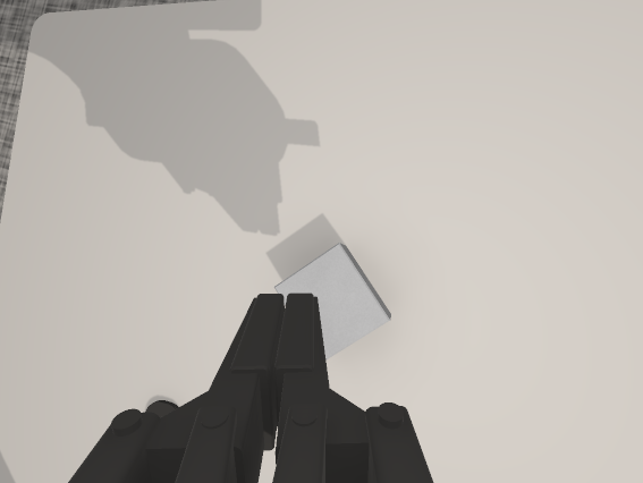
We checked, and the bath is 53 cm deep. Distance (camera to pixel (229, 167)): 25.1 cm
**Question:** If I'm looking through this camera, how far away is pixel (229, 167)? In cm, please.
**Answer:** 25.1 cm.

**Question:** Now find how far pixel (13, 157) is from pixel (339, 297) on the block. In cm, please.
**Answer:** Approx. 32.2 cm.

